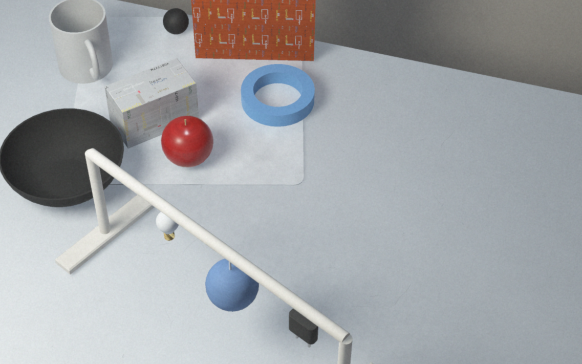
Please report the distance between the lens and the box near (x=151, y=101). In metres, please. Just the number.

1.65

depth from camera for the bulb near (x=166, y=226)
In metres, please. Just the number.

1.41

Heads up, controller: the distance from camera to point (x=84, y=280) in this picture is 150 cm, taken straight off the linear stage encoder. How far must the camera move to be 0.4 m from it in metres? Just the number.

1.1

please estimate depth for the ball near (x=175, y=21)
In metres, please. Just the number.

1.79

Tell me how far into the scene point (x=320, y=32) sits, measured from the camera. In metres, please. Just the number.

2.16

